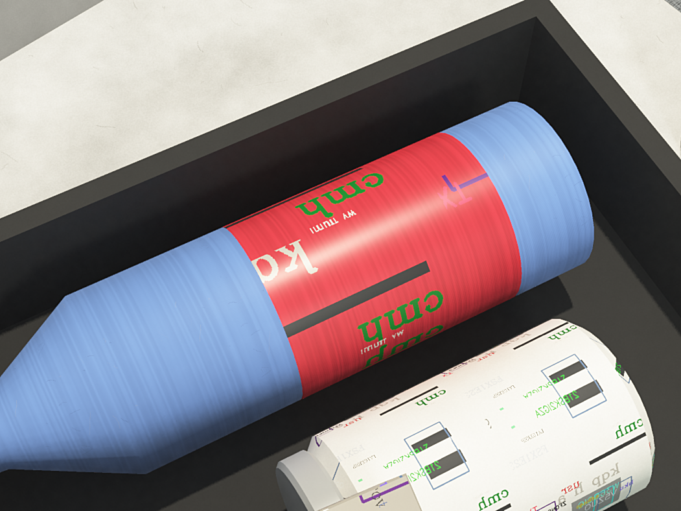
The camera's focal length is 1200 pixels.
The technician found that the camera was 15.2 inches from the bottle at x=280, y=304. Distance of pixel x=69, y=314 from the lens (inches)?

15.1 inches

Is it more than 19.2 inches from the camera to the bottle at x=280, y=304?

No

